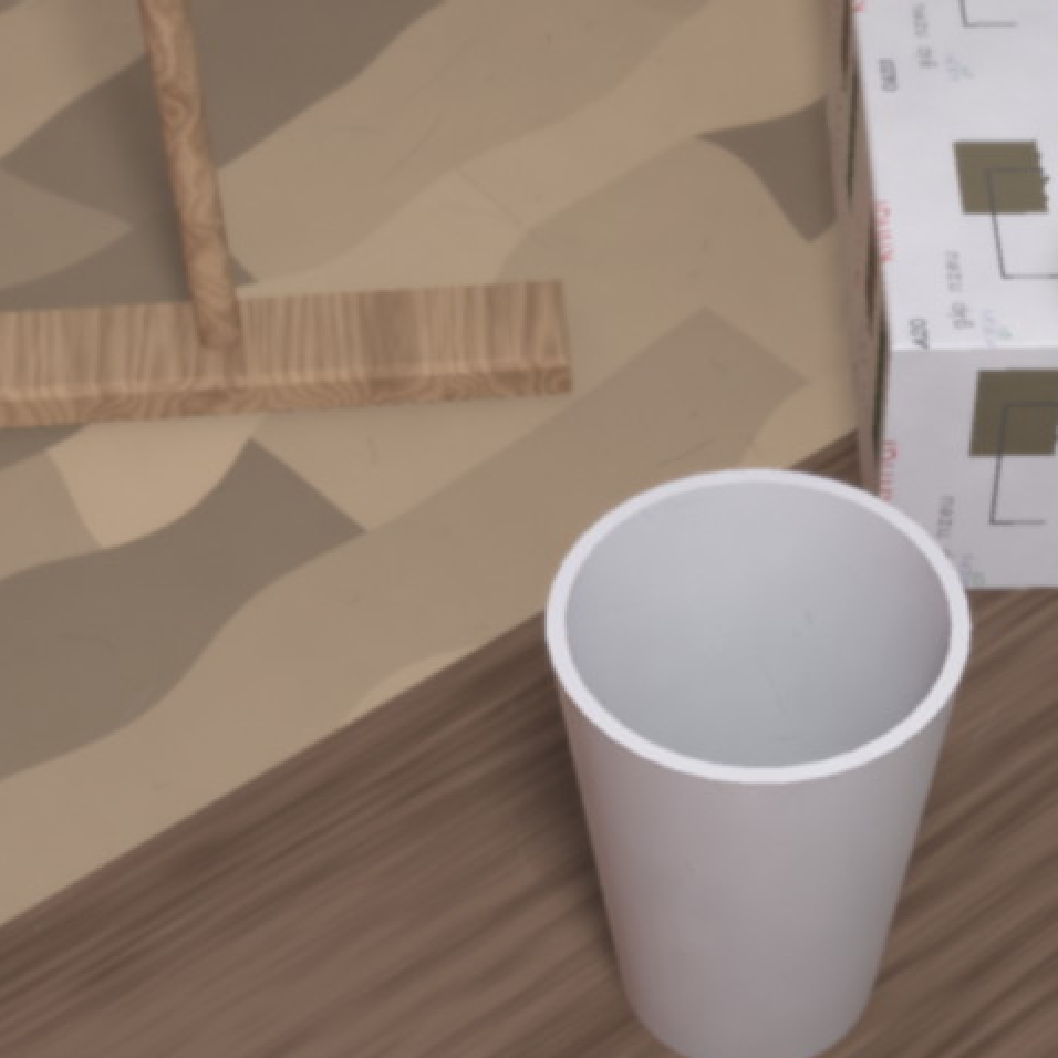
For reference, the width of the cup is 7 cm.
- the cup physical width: 7 cm.
